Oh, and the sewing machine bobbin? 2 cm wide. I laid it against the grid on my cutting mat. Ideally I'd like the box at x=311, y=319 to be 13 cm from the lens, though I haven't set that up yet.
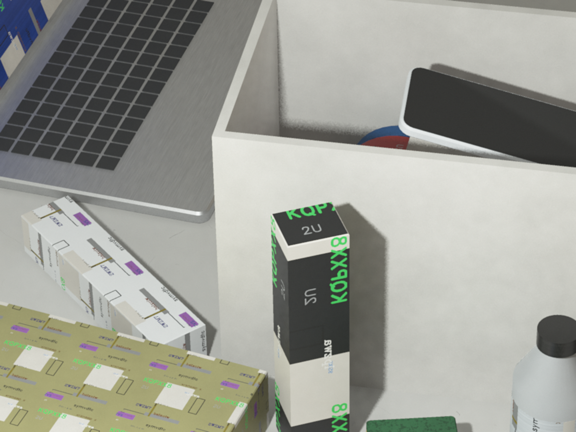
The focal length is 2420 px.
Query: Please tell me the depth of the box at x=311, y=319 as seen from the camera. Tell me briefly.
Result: I'd say 168 cm.
